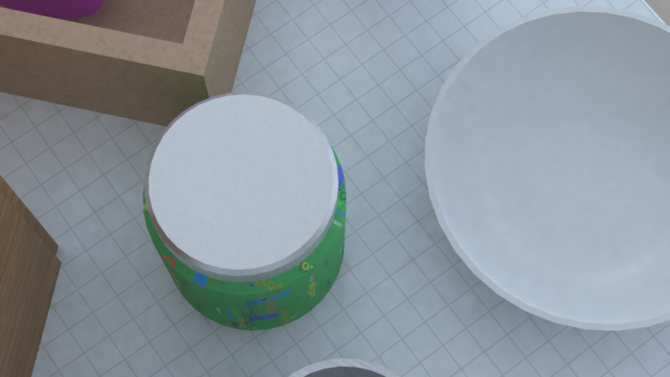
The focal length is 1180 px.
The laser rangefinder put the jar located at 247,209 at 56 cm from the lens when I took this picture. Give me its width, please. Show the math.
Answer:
Distance from the camera = 56.0 cm (your figure)
Opposite edges: (143, 207), (345, 214)
Size in pixels = √((345 - 143)² + (214 - 207)²) = 202 px
Actual size = distance from the camera × size in pixels / focal length = 56.0 × 202 / 1180 = 9.6 cm
